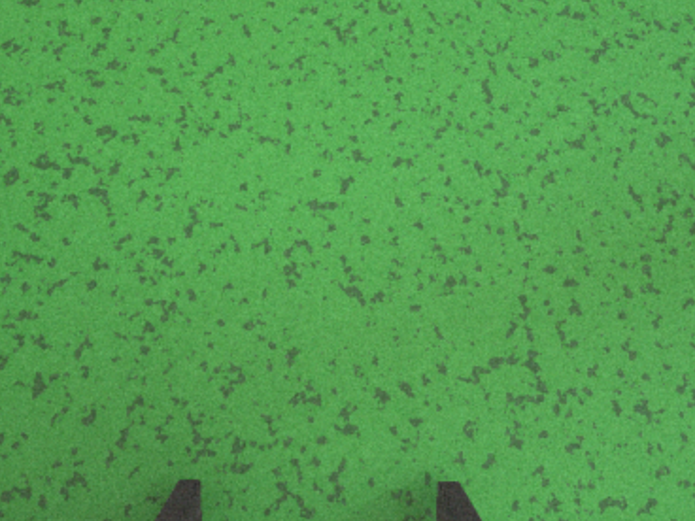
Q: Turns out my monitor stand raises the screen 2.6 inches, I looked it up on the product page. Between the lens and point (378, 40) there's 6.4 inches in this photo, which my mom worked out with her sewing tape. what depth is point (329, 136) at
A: 6 inches
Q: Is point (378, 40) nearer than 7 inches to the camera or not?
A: yes
